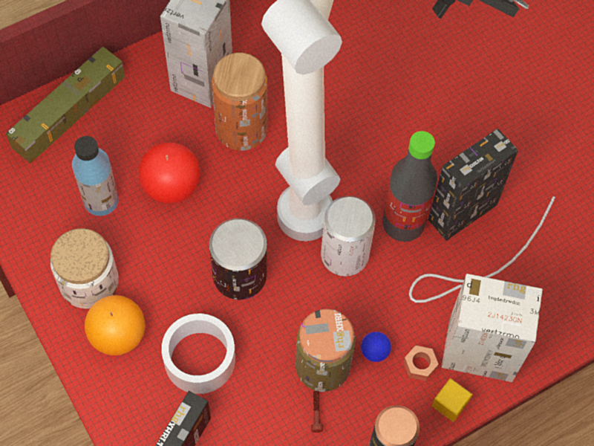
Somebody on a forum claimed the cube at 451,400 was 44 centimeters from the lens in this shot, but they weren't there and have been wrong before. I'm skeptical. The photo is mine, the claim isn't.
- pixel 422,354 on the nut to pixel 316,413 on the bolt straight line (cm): 16
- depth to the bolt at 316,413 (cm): 158
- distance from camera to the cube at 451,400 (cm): 157
